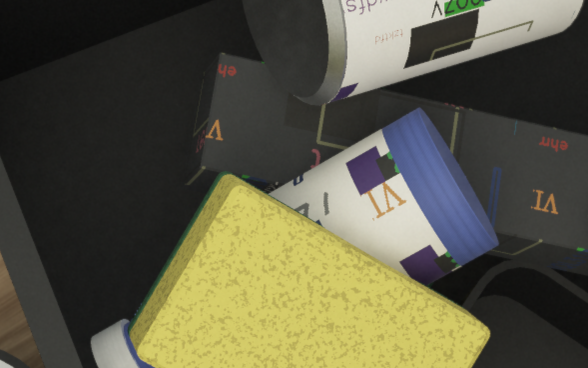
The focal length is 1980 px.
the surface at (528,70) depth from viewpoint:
87.2 centimetres
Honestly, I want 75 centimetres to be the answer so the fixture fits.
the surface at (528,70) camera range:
87.2 centimetres
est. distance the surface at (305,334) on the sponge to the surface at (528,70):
25 centimetres
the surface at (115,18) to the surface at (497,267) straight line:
19.4 centimetres
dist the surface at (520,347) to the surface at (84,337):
18.3 centimetres
